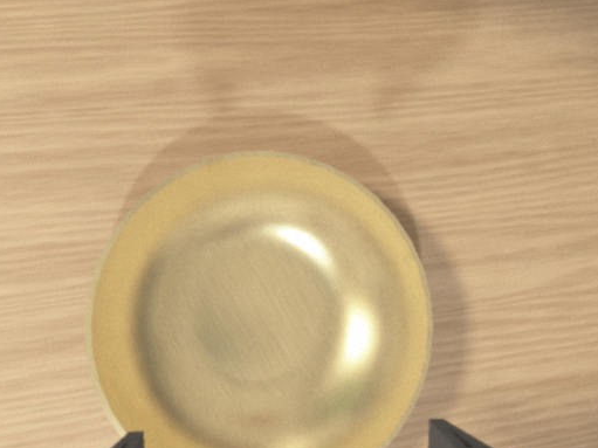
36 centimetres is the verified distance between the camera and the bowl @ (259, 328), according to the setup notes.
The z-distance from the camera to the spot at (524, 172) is 43 centimetres.
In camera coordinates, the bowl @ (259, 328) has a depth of 36 centimetres.
